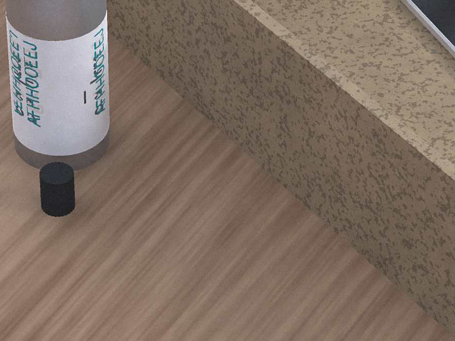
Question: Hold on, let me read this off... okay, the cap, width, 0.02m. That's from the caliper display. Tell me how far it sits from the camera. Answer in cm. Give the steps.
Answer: Physical span = 2.0 cm (your figure)
Edge pixels: (40, 190), (74, 188)
Span in the image = √((74 - 40)² + (190 - 188)²) = 34 px
Focal length ≈ 2210 px
Depth = focal length × physical span / span in the image = 2210 × 2.0 / 34 = 130.0 cm
